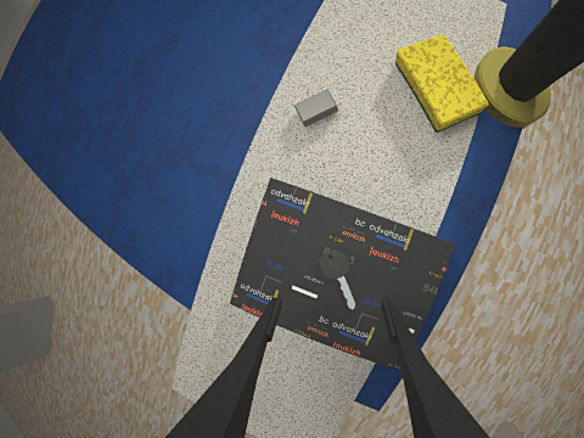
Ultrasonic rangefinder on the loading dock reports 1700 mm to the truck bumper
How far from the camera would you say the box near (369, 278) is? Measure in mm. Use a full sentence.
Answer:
Relative to the camera, the box near (369, 278) sits at a depth of 234 mm.
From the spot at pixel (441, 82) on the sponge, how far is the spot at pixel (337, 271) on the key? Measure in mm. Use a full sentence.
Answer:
The vector from the spot at pixel (441, 82) on the sponge to the spot at pixel (337, 271) on the key has a length of 200 mm.
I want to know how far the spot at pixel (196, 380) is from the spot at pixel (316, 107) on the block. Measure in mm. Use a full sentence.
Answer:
Between the spot at pixel (316, 107) on the block and the spot at pixel (196, 380), the distance is 348 mm.
